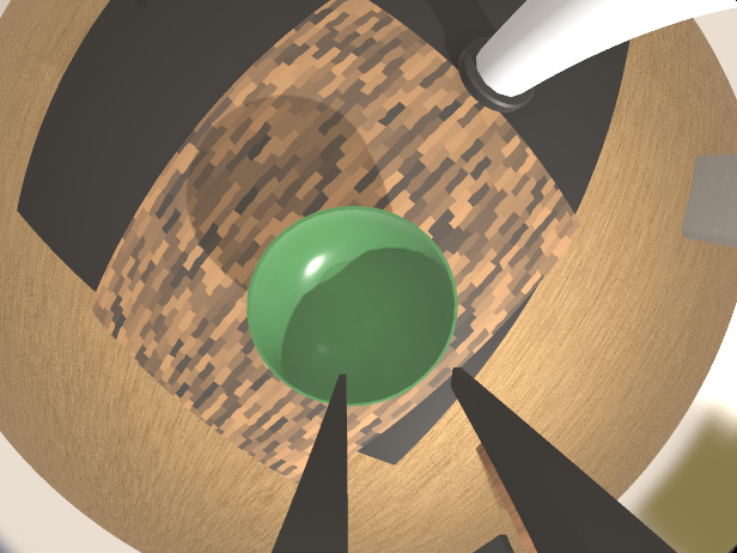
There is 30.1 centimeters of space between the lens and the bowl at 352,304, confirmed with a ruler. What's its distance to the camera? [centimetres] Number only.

30.1

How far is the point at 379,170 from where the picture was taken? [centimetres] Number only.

27.9

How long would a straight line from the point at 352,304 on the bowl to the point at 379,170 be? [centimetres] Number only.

13.7

